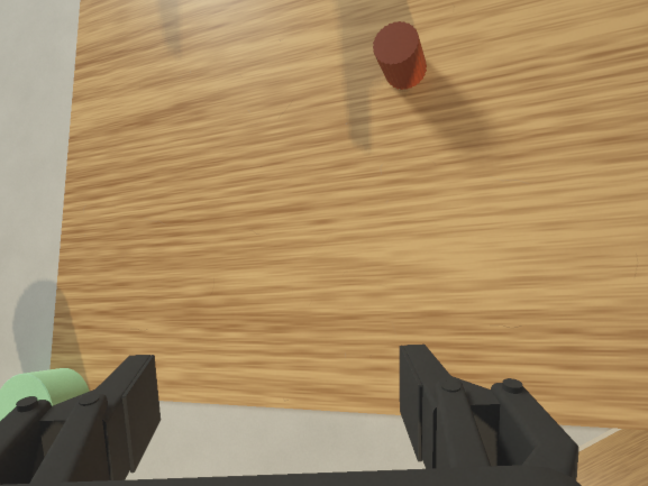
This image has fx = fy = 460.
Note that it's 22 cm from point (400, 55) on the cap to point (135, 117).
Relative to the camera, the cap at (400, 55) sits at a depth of 25 cm.
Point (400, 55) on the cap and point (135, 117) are 22 cm apart.
